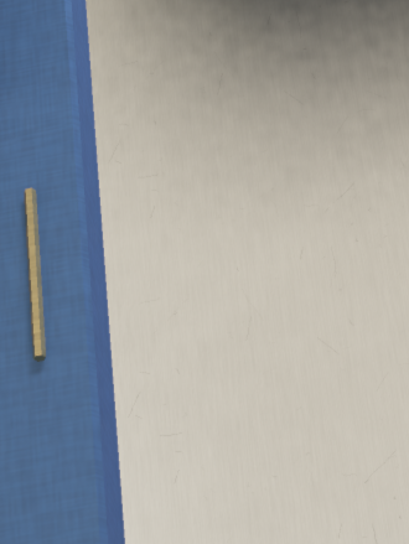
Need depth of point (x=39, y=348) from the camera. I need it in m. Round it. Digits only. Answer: 0.8
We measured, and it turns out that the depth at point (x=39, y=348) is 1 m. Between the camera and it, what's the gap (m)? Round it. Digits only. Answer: 1
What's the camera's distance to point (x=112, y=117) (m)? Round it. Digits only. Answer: 2.66
